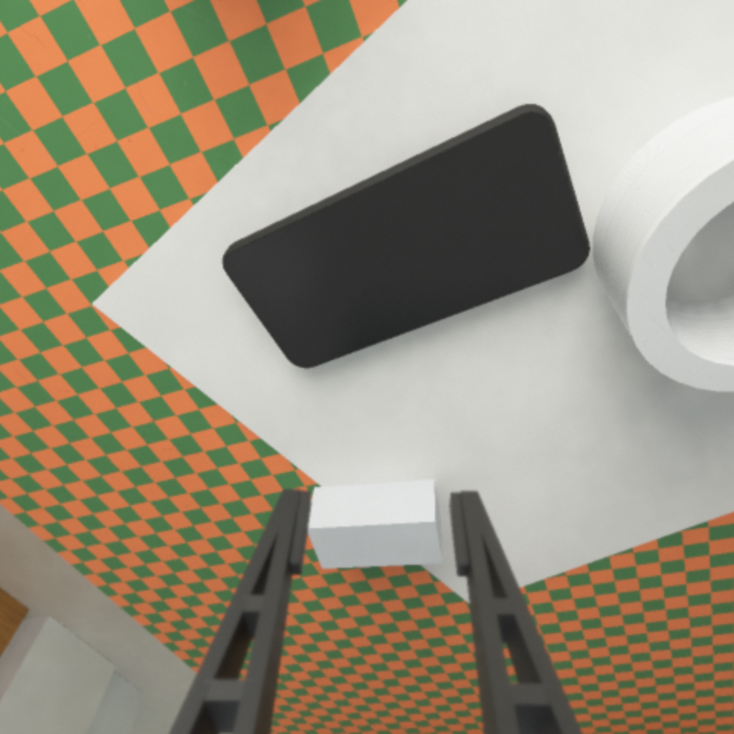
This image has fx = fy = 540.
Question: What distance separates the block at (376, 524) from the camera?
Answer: 312 mm

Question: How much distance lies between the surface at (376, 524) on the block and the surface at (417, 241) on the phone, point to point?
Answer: 168 mm

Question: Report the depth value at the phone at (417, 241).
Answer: 228 mm

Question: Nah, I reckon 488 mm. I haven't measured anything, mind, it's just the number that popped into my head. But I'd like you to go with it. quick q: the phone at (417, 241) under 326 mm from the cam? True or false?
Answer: True

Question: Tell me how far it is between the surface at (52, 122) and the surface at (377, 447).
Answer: 222 mm

